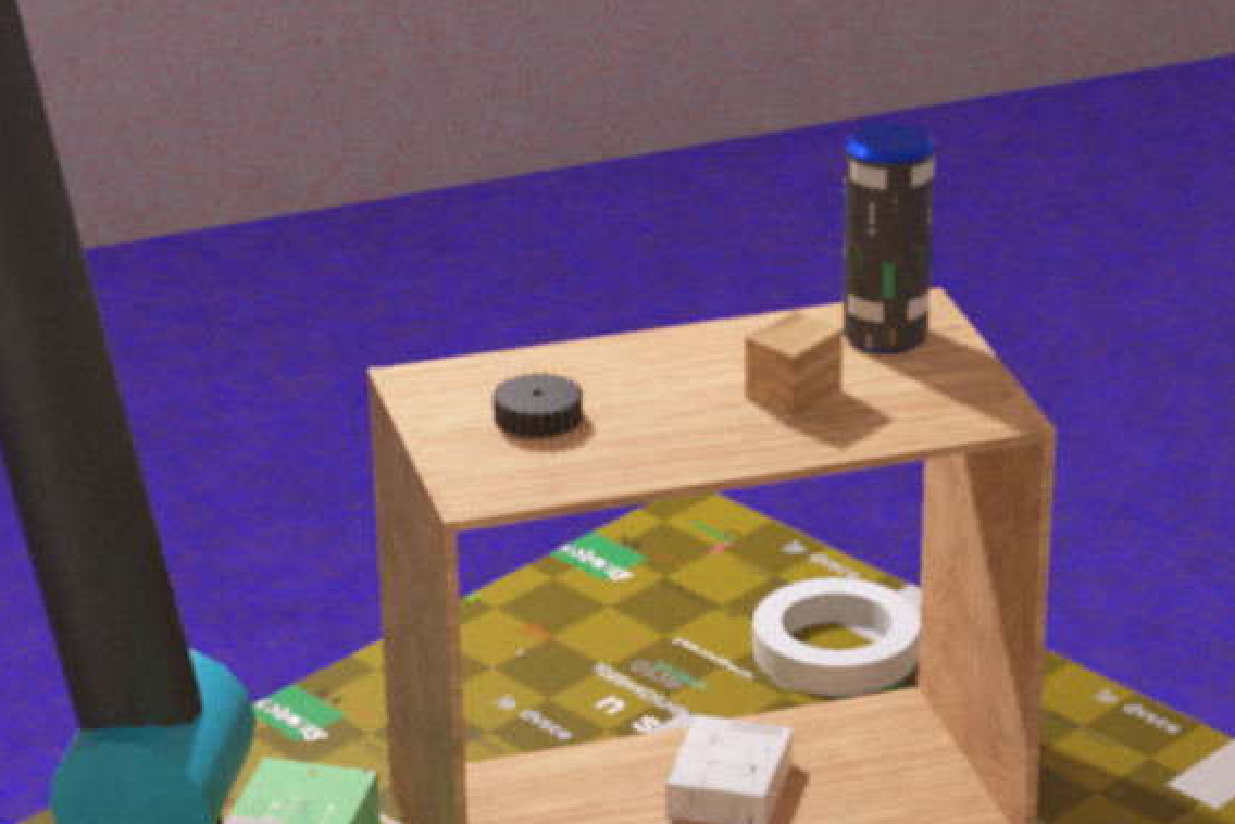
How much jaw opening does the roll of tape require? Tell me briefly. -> Something like 0.11 meters.
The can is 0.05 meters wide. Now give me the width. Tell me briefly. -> That's given as 0.05 meters.
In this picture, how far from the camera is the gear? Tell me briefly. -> The camera is 2.07 meters from the gear.
